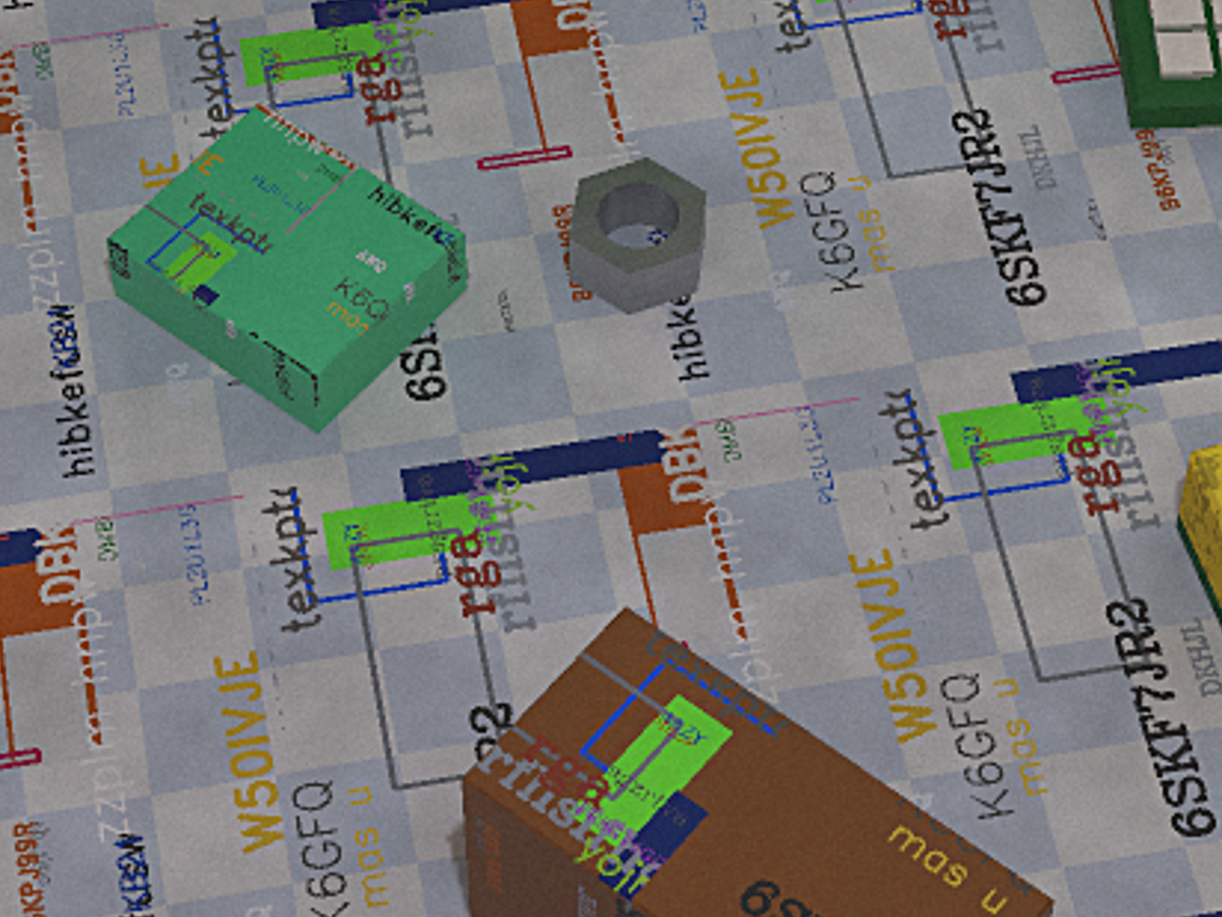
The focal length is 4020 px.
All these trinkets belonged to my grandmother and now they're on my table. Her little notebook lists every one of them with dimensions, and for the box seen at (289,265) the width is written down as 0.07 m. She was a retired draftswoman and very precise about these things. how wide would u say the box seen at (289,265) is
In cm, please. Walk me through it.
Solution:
True span ≈ 7.0 cm (as stated)
Answer: 7.0 cm
